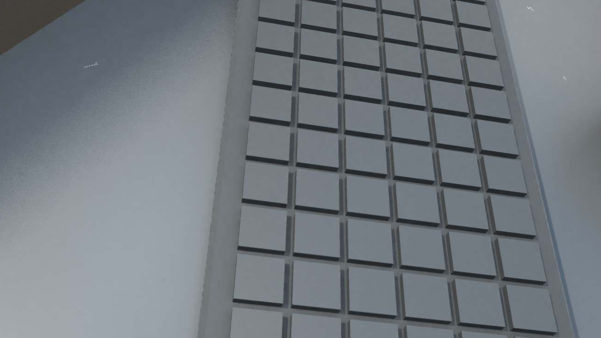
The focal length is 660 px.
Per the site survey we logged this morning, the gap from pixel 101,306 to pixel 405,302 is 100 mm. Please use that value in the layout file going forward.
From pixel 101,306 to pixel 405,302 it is 100 mm.
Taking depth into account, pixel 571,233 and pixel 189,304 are 158 mm apart.
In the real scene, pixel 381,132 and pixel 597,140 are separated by 116 mm, point to point.
